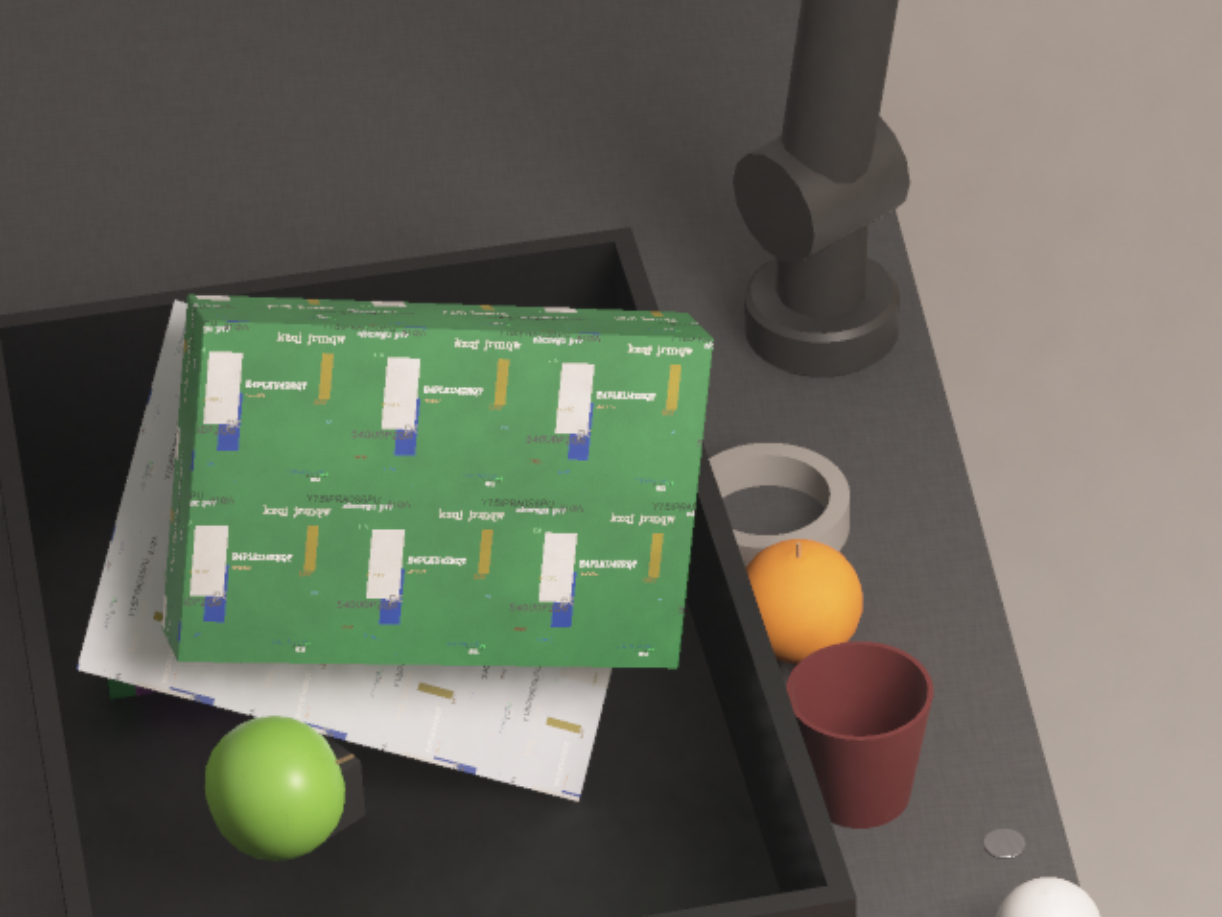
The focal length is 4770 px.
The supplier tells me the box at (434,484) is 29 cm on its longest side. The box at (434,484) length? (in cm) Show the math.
Physical size ≈ 29.0 cm (your figure)
No estimate is needed, so the answer is 29.0 cm.
